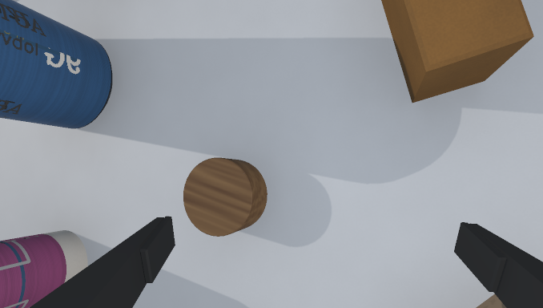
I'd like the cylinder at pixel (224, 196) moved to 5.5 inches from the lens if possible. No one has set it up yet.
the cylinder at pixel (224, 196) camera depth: 6 inches
